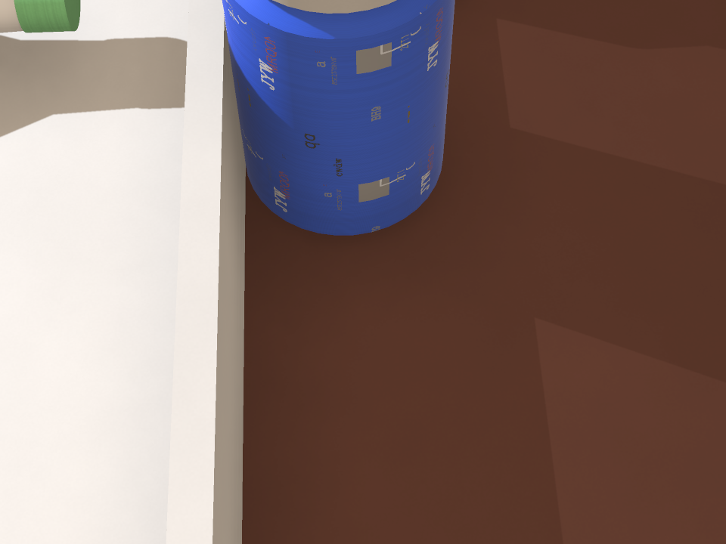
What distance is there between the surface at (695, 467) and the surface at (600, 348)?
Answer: 48mm
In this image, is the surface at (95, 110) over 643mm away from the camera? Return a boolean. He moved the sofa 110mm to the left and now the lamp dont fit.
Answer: false
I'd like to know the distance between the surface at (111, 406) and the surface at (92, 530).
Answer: 40mm
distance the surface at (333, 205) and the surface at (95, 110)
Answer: 105mm
